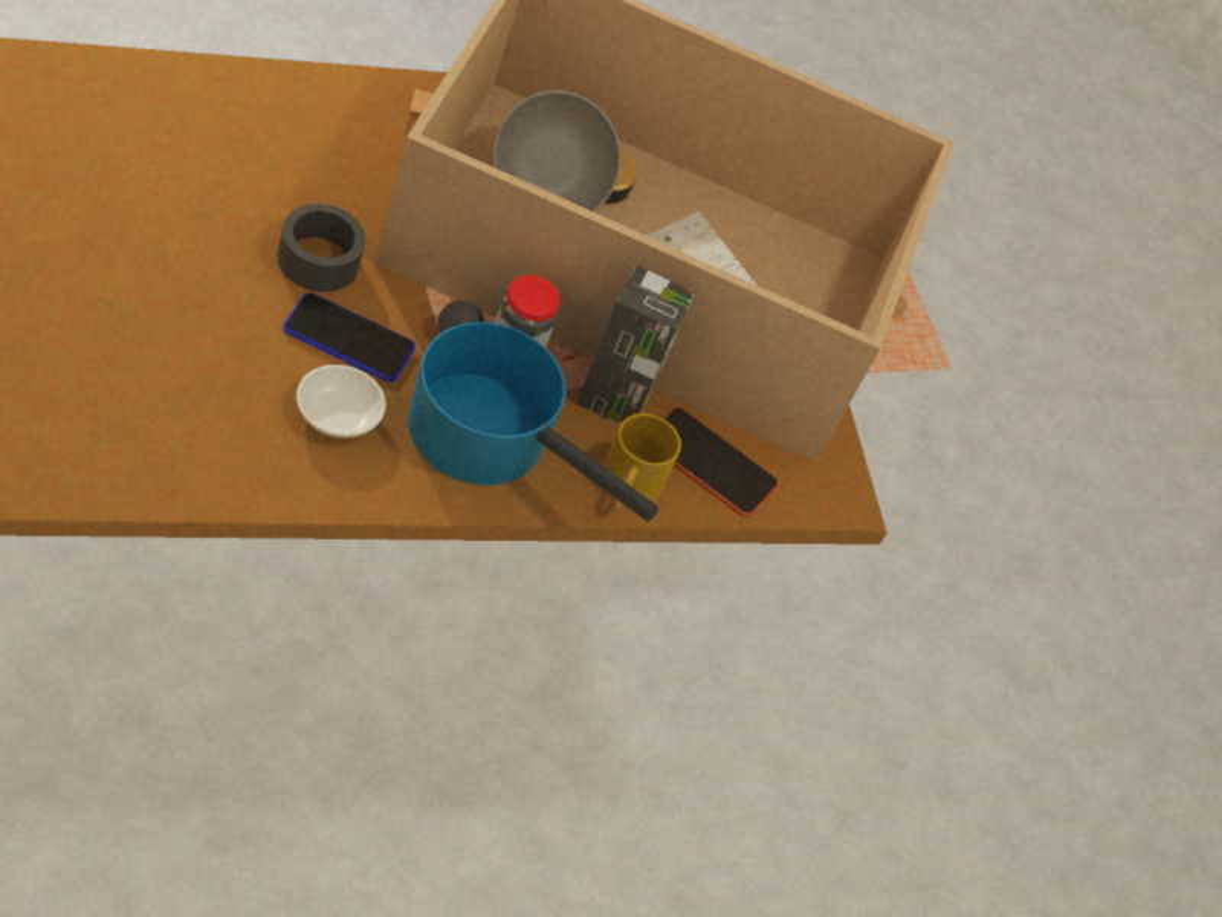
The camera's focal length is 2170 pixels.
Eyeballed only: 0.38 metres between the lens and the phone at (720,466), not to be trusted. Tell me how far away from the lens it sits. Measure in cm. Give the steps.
Physical span ≈ 12.8 cm
Edges: (680, 439), (765, 501)
Span in pixels = √((765 - 680)² + (501 - 439)²) = 105 px
Depth = focal length × physical span / span in pixels = 2170 × 12.8 / 105 = 264.5 cm
